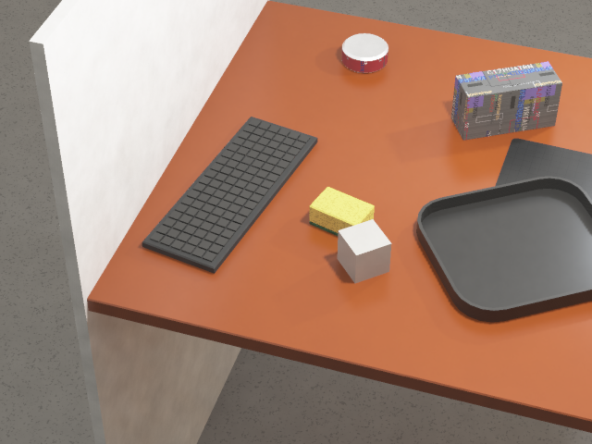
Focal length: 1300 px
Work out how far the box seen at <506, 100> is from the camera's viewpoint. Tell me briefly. I'd estimate 7.2 feet.
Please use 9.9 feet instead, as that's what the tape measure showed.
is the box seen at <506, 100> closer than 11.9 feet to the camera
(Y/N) Y
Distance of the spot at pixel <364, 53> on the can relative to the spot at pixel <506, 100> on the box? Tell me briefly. 1.4 feet
